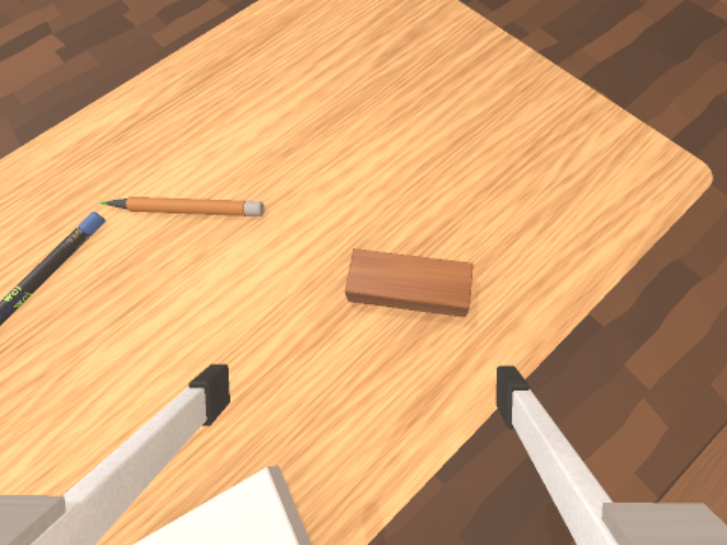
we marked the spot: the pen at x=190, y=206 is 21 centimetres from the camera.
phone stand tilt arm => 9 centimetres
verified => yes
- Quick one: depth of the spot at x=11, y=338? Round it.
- 20 centimetres
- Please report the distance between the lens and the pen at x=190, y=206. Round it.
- 21 centimetres
